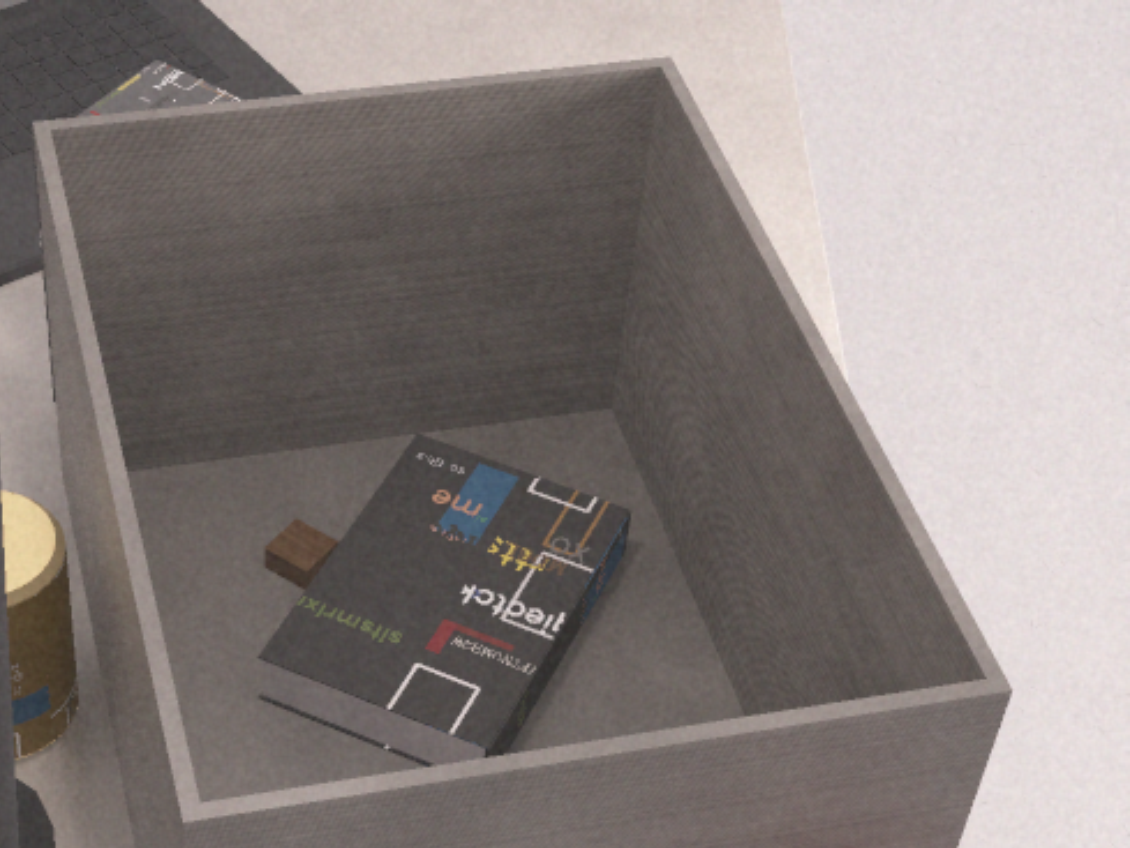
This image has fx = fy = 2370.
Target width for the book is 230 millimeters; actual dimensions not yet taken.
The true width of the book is 121 millimeters.
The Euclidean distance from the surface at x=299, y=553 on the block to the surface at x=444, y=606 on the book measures 86 millimeters.
